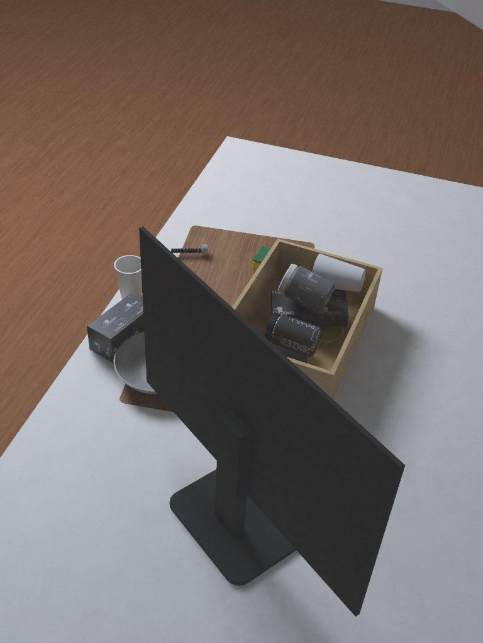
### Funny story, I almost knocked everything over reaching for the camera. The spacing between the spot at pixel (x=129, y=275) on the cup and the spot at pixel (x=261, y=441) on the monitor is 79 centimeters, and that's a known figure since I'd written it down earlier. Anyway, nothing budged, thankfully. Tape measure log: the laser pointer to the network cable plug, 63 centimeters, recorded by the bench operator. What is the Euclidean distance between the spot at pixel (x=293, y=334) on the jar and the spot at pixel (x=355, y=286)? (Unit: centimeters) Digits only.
23.9

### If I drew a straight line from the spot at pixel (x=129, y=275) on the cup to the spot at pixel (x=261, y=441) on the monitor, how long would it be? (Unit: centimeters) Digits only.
79

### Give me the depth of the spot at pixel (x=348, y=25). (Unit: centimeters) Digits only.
580.2

